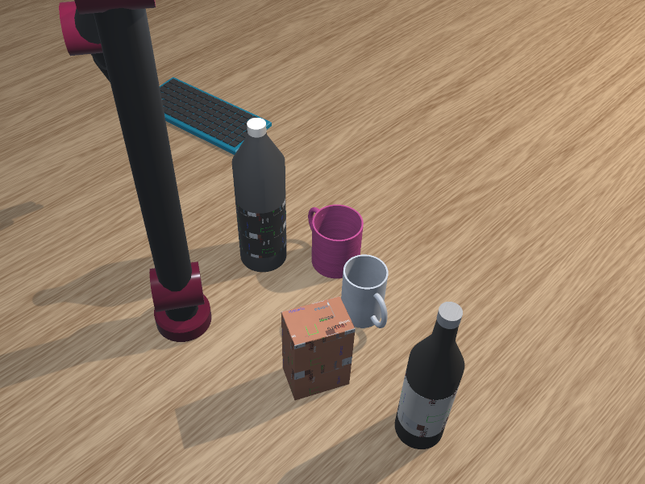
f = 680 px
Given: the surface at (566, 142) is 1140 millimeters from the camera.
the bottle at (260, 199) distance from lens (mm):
831
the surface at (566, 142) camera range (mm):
1140
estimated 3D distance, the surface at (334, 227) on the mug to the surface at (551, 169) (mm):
390
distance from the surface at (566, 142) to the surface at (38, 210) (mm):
843
